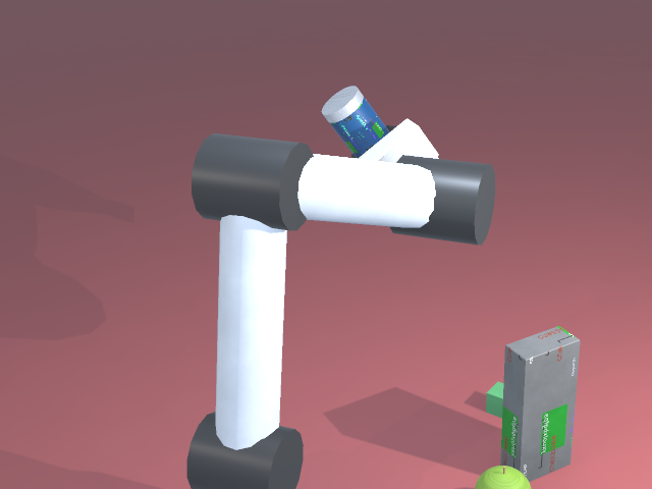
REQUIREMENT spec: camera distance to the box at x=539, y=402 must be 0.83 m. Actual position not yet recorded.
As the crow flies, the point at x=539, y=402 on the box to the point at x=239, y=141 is 0.501 m.
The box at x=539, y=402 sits 1.243 m from the camera.
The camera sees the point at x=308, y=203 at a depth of 1.102 m.
